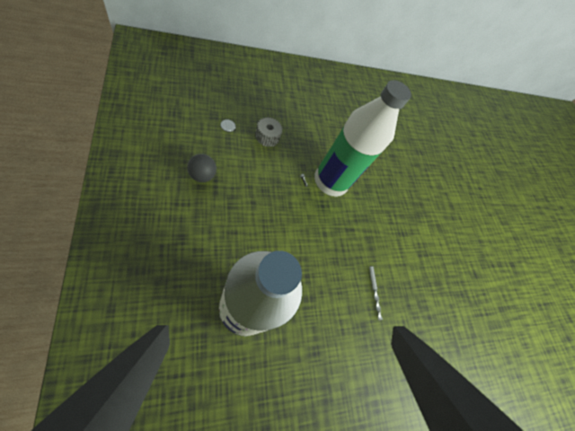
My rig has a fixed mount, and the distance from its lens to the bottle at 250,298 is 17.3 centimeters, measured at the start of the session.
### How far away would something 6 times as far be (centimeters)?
103.8 centimeters.

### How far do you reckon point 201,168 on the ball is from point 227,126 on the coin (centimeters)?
Approx. 9.9 centimeters.

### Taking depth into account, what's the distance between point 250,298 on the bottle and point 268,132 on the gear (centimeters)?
Approx. 25.7 centimeters.

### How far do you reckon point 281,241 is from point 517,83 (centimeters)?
Approx. 66.9 centimeters.

